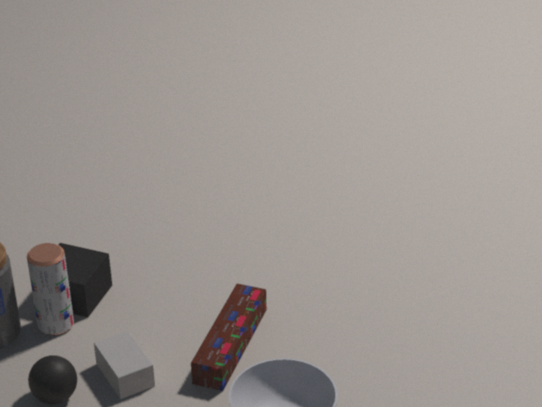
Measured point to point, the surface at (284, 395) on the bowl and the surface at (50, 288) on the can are 0.4 m apart.
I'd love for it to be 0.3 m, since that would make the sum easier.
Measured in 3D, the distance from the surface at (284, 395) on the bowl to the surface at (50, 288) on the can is 0.4 m.
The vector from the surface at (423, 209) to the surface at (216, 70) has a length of 0.6 m.
